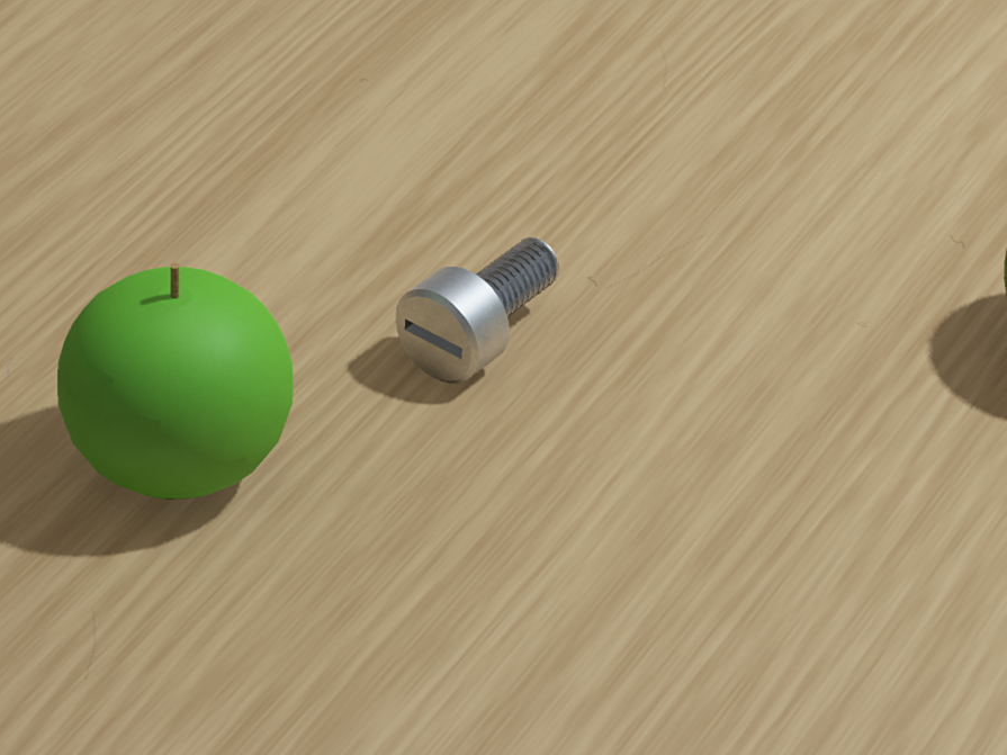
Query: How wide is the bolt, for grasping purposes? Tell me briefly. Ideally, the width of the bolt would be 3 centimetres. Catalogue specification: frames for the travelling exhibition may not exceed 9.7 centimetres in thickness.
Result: The bolt has a width of 2.6 centimetres.
